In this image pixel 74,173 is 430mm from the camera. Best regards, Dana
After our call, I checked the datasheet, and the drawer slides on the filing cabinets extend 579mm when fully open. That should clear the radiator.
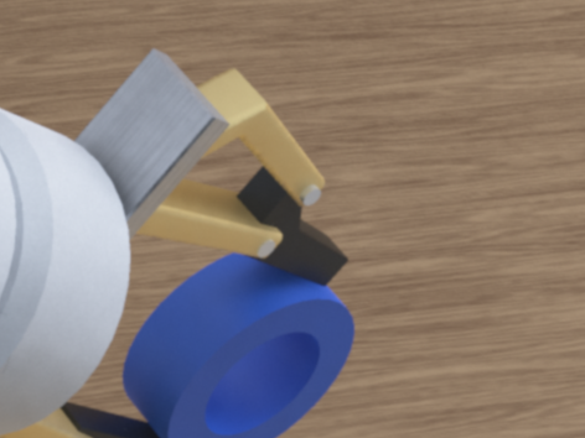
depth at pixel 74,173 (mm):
430
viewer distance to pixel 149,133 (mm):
445
